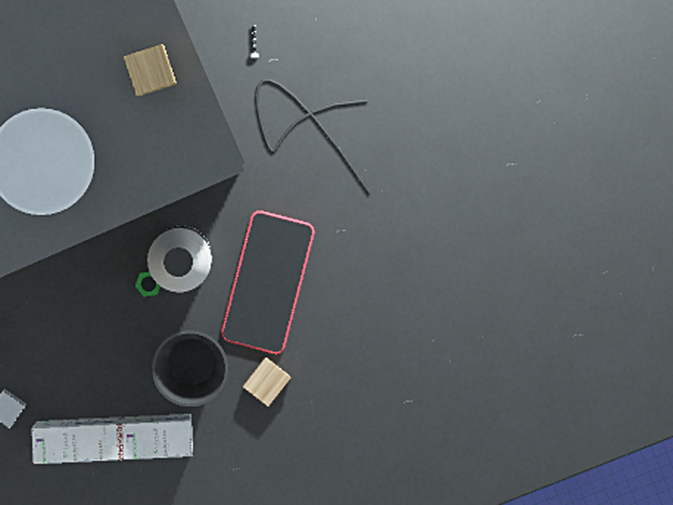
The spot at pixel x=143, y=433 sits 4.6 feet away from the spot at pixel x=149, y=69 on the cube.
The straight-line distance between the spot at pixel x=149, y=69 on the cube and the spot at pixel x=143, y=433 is 4.6 feet.
